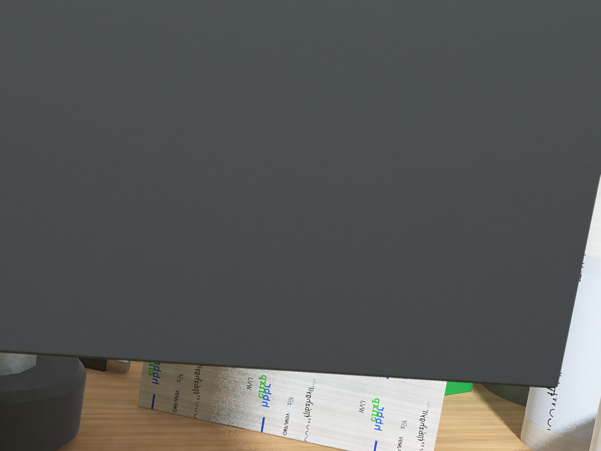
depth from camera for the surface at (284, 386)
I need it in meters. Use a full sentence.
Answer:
The distance from the camera to the surface at (284, 386) is 0.671 m.
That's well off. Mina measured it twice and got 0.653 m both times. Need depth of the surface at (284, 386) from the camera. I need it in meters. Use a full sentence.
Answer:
Measured from the camera, the surface at (284, 386) is 0.653 m away.
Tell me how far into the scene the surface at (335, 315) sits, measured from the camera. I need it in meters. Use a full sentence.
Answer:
Along the camera's viewing axis, the surface at (335, 315) is 0.359 m out.
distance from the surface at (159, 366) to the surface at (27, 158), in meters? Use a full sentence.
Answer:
The segment joining the surface at (159, 366) and the surface at (27, 158) has a length of 0.349 m.
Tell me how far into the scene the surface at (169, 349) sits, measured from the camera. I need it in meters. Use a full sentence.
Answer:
Relative to the camera, the surface at (169, 349) sits at a depth of 0.347 m.
